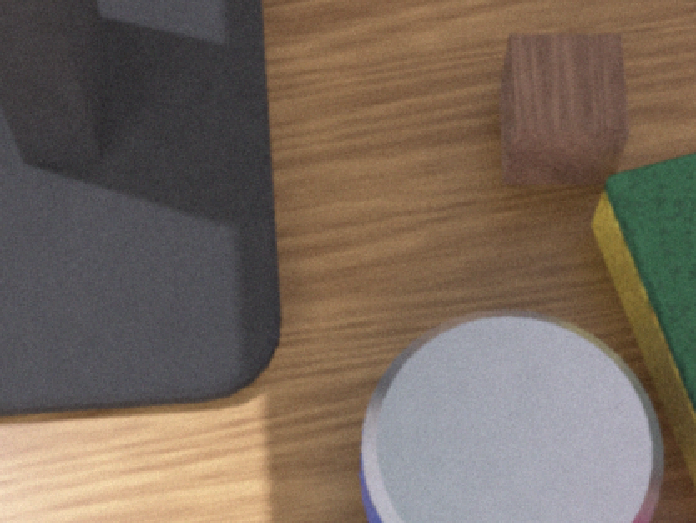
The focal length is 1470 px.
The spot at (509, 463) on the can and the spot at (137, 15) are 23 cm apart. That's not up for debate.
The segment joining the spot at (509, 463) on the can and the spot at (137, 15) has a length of 23 cm.
